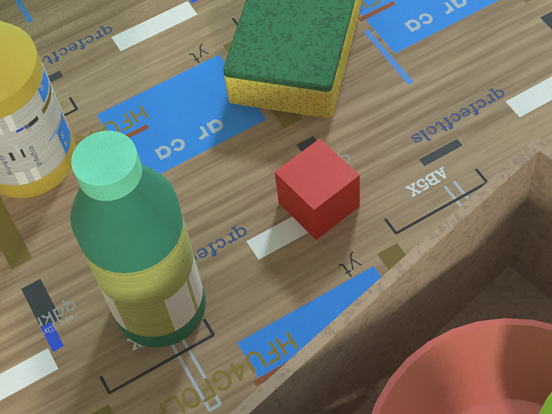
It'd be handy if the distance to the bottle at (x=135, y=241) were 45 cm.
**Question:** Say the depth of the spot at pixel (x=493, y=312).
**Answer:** around 57.5 cm

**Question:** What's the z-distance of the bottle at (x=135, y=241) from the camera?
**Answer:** around 48.7 cm

